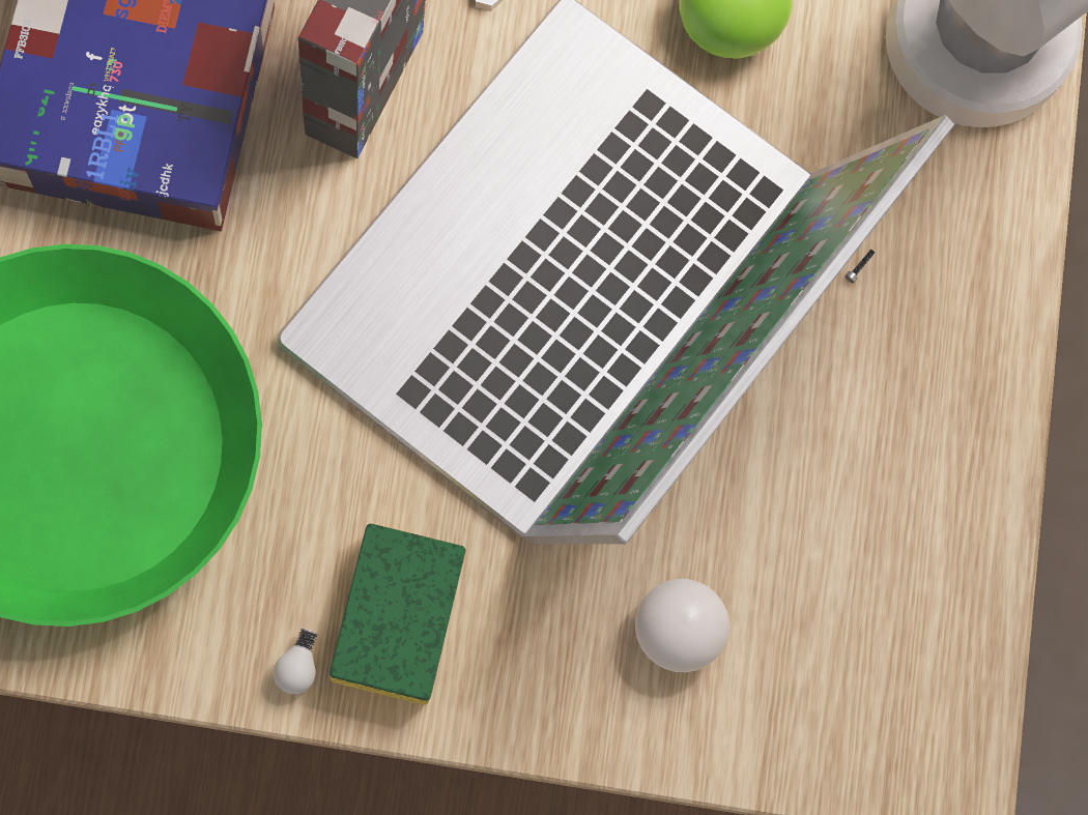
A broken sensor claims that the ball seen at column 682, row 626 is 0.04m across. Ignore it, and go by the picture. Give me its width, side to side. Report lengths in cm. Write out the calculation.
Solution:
Distance from the camera ≈ 125.8 cm
Edge pixels: (635, 625), (728, 625)
Size in the image = 728 - 635 = 93 px
Focal length ≈ 2090 px
Real size = distance from the camera * size in the image / focal length = 125.8 * 93 / 2090 = 5.6 cm
